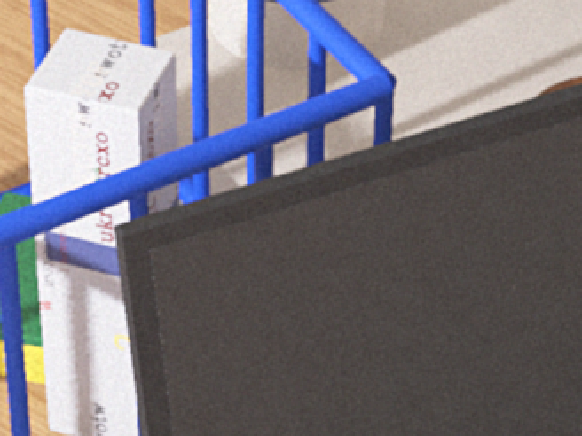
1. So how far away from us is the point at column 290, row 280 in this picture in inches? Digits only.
32.8
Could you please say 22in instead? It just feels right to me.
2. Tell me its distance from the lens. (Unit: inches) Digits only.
32.8
